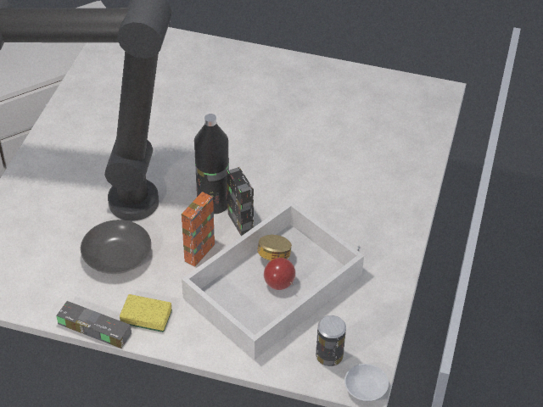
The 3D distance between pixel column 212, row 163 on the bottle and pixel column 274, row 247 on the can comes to 0.27 meters.
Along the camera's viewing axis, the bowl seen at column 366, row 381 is 2.59 meters out.
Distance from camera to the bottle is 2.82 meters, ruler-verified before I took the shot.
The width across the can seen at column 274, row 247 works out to 0.08 meters.
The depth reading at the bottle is 2.82 meters.
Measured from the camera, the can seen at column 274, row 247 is 2.79 meters away.
